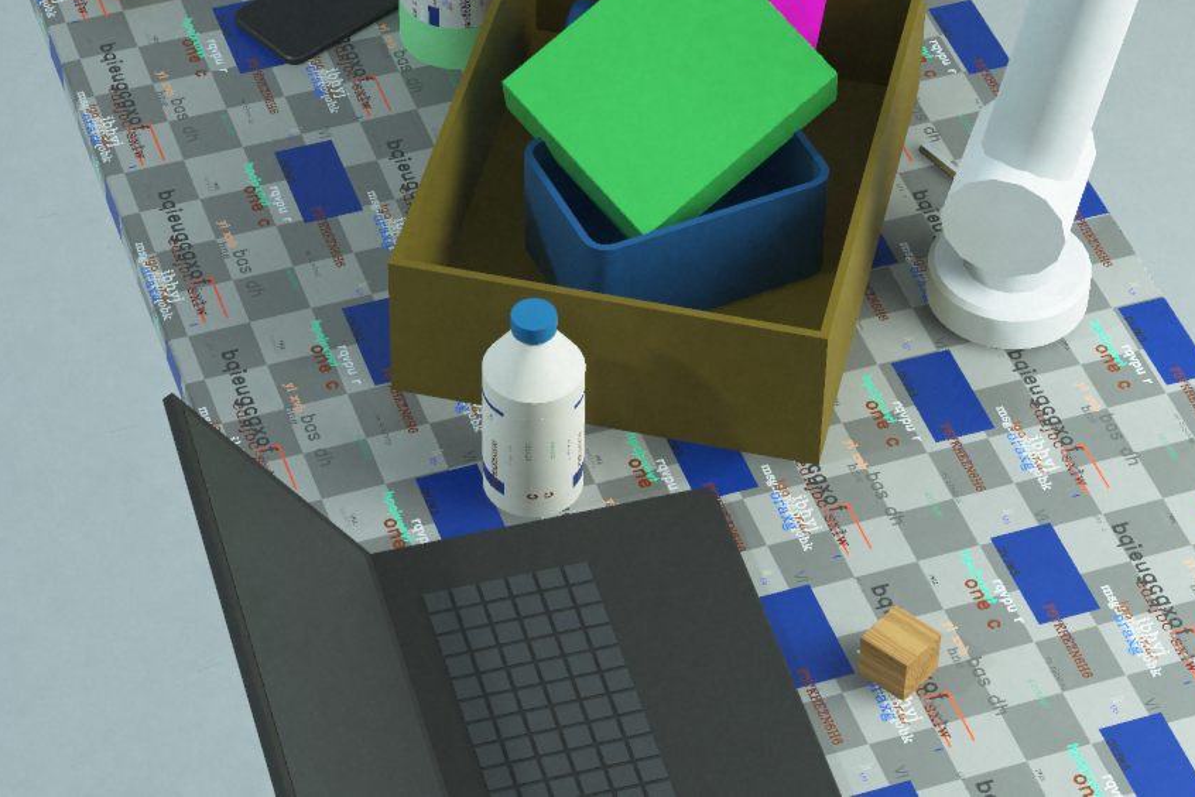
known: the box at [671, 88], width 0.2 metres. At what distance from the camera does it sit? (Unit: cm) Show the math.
Physical span ≈ 20.0 cm (from the question)
Edges: (569, 174), (770, 4)
Span in pixels = sqrt((770 - 569)^2 + (174 - 4)^2) = 263 px
Focal length ≈ 4040 px
Depth = focal length * physical span / span in pixels = 4040 * 20.0 / 263 = 307.2 cm
